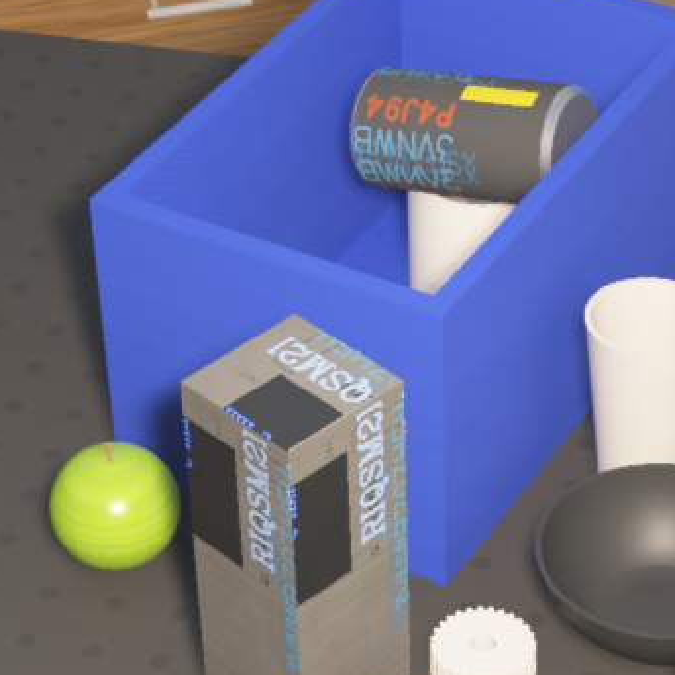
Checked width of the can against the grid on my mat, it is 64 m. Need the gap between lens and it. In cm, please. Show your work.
64 m can't be right, so I'll go by the picture.
Physical size ≈ 6.4 cm
Edge pixels: (466, 197), (478, 76)
Size in the image = √((478 - 466)² + (197 - 76)²) = 122 px
Focal length ≈ 2760 px
Distance = focal length × physical size / size in the image = 2760 × 6.4 / 122 = 144.8 cm
